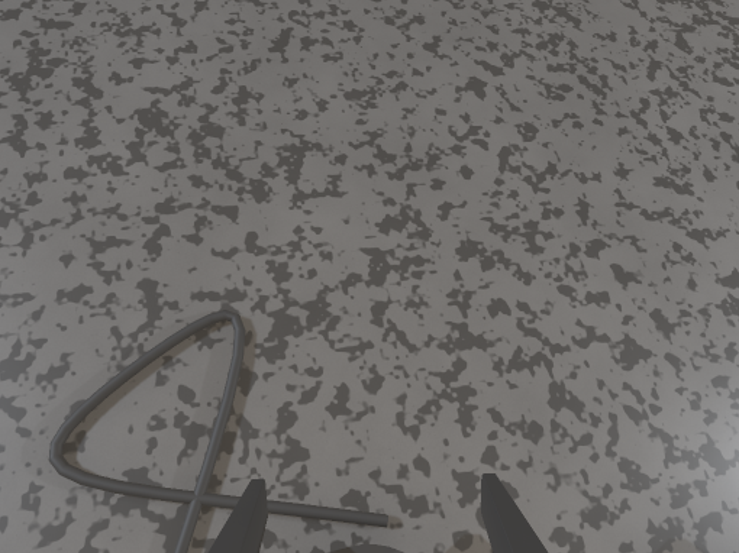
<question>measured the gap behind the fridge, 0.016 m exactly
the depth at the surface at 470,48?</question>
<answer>~0.345 m</answer>
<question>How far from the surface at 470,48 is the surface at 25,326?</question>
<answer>~0.283 m</answer>
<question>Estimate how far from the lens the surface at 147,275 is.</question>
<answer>~0.244 m</answer>
